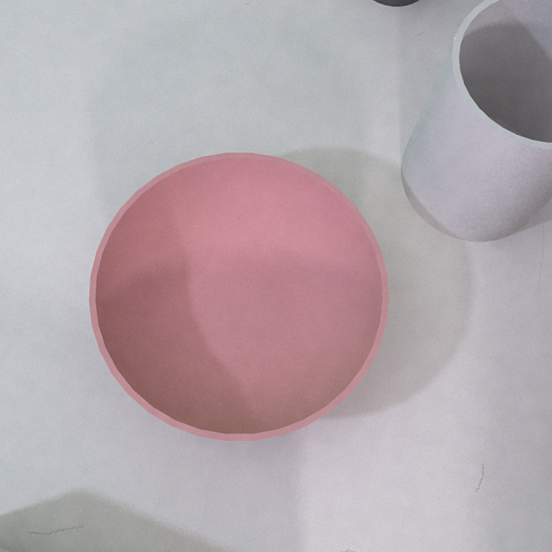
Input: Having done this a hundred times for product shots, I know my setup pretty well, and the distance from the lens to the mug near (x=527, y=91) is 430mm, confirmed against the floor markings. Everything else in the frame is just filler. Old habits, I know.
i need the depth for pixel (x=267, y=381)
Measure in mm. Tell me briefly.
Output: Relative to the camera, pixel (x=267, y=381) sits at a depth of 411 mm.
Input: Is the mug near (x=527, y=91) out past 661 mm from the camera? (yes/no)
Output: No
